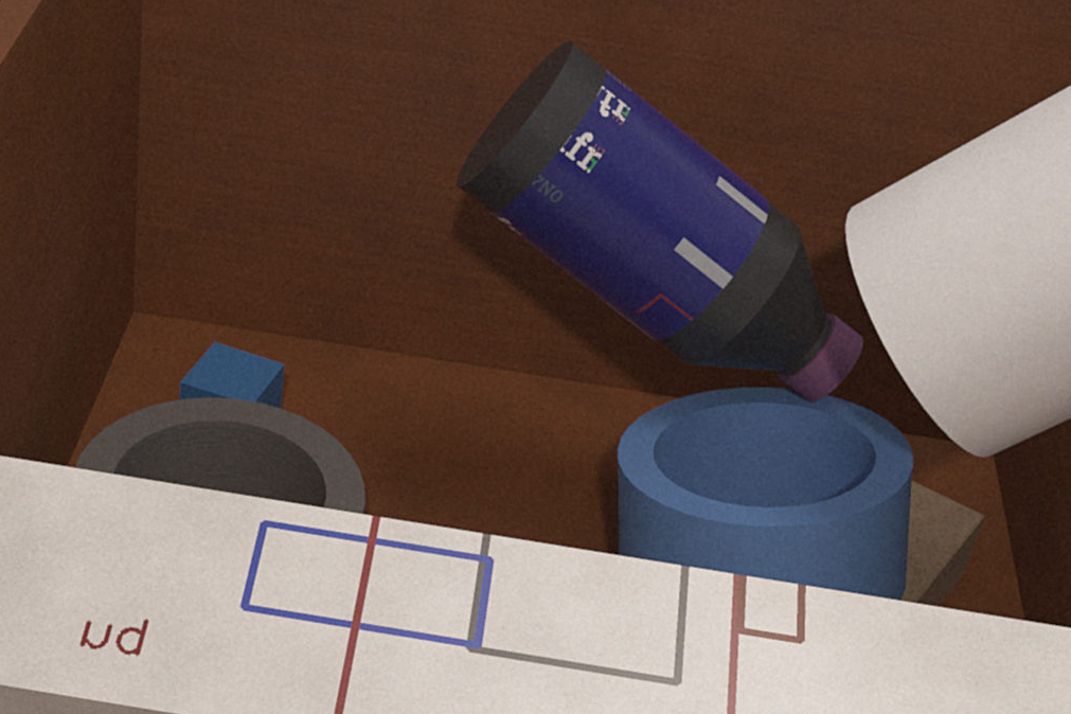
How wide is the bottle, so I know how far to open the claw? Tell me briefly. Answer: The physical width of the bottle comes out to 0.062 m.
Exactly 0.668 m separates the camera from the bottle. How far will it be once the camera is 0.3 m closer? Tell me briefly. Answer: That would be 0.368 m.
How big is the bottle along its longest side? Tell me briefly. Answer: Along its longest axis, the bottle measures 0.154 m.
